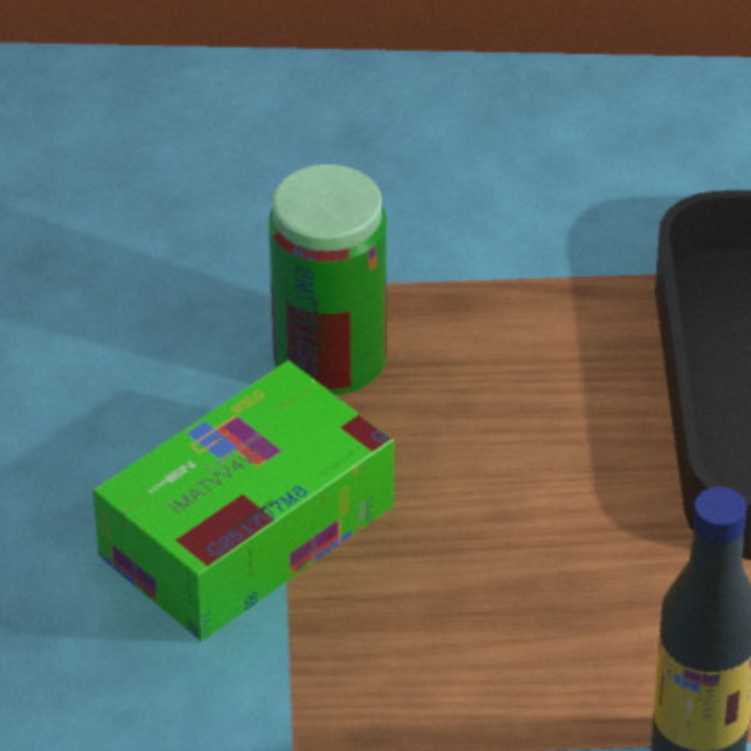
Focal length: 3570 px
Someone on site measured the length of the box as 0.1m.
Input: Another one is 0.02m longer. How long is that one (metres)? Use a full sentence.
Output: That would be 0.12m.
